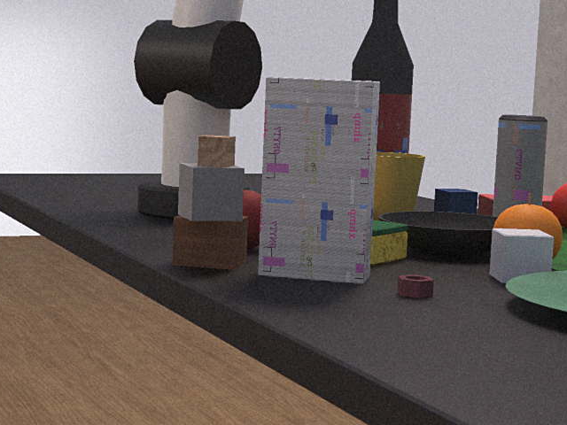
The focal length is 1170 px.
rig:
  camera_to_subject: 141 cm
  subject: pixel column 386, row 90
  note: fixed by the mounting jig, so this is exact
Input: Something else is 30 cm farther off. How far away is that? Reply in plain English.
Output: Going by the figure you gave, it's 171 cm.
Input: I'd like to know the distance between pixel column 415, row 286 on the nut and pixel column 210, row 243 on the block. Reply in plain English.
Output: It comes to 19.5 cm.
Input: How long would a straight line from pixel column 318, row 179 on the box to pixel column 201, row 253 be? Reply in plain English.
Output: 12.8 cm
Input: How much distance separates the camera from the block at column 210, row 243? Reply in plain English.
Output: 100.9 cm from the camera.
